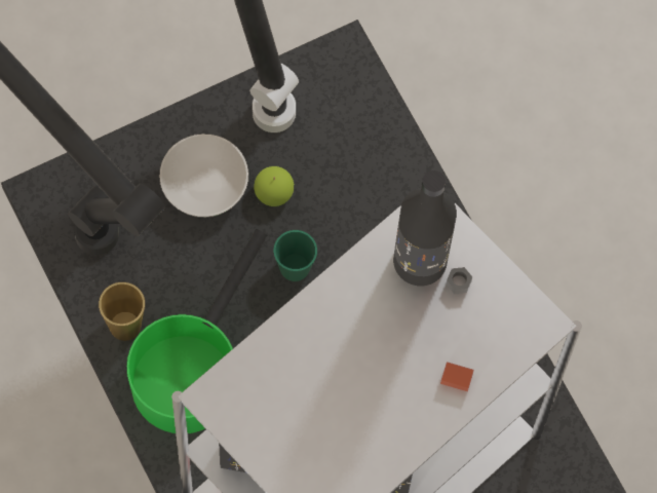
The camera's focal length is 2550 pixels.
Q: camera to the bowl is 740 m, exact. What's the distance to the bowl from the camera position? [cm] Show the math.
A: 740 m can't be right, so I'll go by the picture.
Actual span ≈ 14.2 cm
Opposite edges: (160, 175), (247, 175)
Apparent span = 247 - 160 = 87 px
Distance = focal length × actual span / apparent span = 2550 × 14.2 / 87 = 416.2 cm
